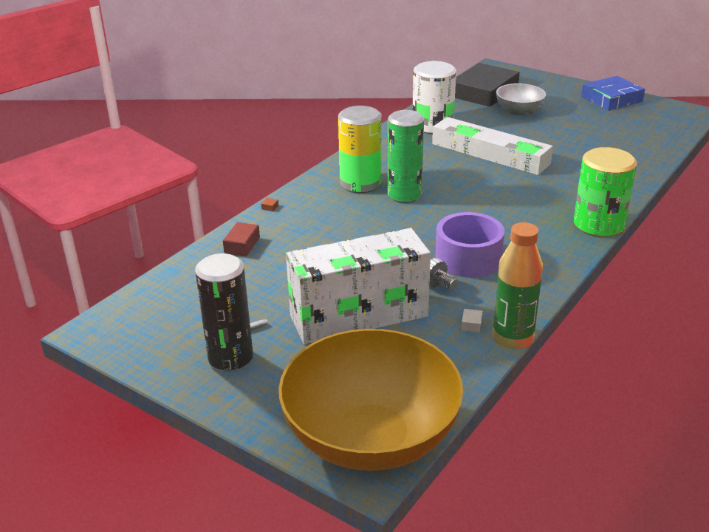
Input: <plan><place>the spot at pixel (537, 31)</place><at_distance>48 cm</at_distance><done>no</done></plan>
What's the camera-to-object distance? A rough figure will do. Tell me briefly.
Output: The depth is 373 cm.
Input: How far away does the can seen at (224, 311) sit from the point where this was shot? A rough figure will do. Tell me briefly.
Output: 95 cm from the camera.
